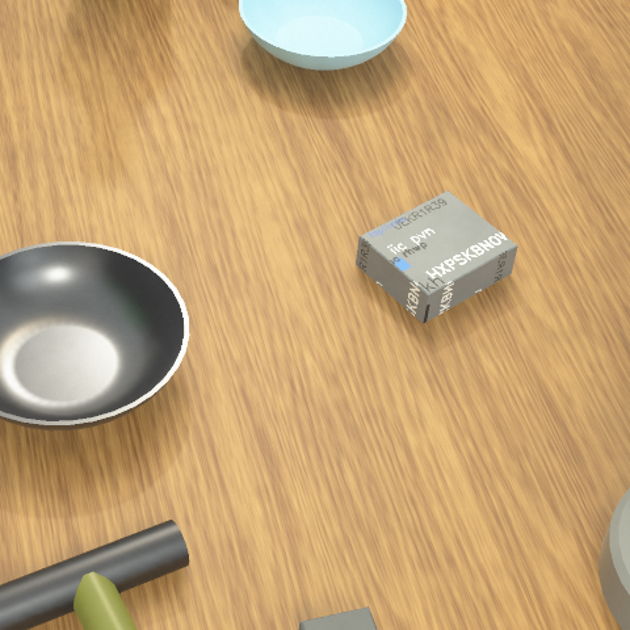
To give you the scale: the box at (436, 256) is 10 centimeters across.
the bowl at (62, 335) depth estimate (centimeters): 108
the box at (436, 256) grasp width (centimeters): 10
